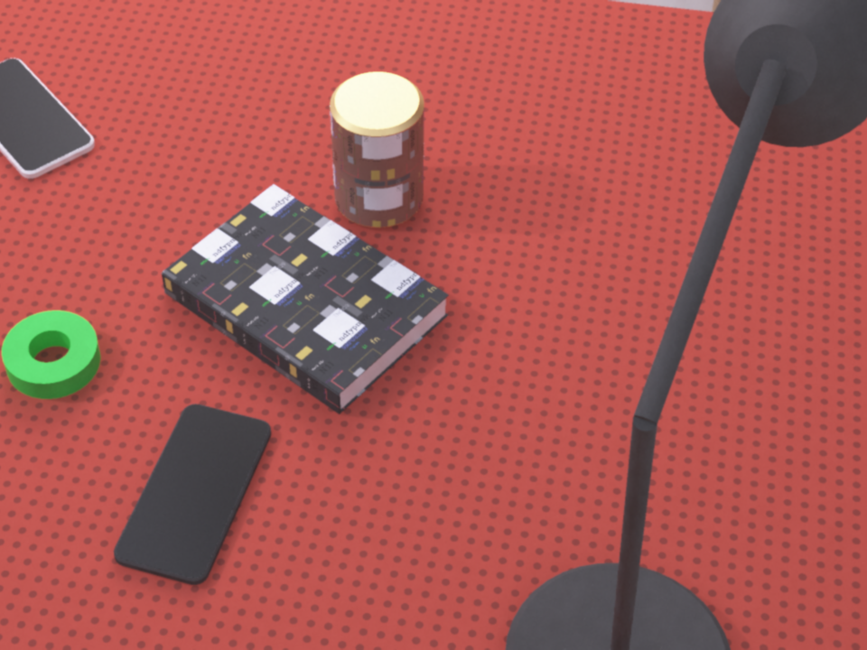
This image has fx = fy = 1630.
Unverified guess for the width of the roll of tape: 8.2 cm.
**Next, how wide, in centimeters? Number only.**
7.1

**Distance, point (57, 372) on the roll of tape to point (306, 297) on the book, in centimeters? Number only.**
19.7

